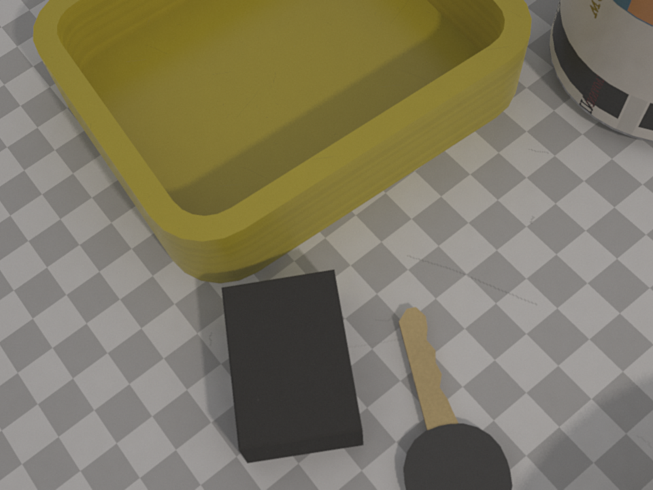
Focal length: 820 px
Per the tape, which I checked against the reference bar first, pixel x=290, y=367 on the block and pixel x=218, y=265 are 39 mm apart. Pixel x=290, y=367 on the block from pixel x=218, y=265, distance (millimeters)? 39
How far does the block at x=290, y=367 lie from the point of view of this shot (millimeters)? 213
